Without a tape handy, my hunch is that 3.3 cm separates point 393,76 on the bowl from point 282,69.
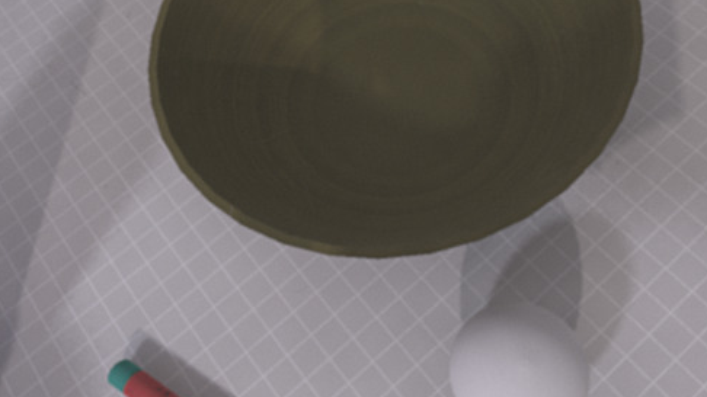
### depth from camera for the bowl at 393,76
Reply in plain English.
Around 23 cm.

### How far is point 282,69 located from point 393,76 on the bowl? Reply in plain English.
4.5 cm or so.

